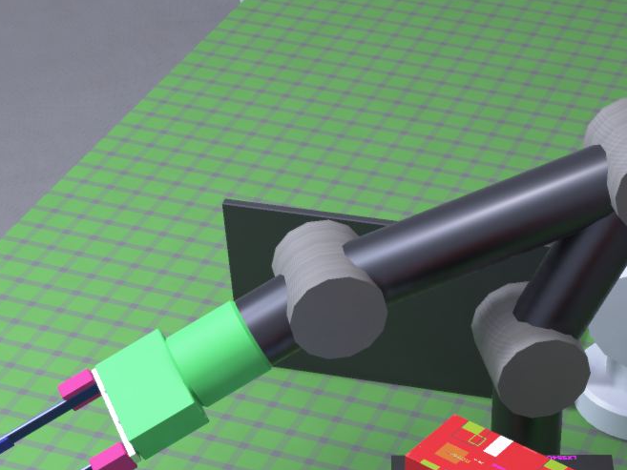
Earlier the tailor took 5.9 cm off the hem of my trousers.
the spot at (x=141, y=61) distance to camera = 420 cm.
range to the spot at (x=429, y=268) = 149 cm.
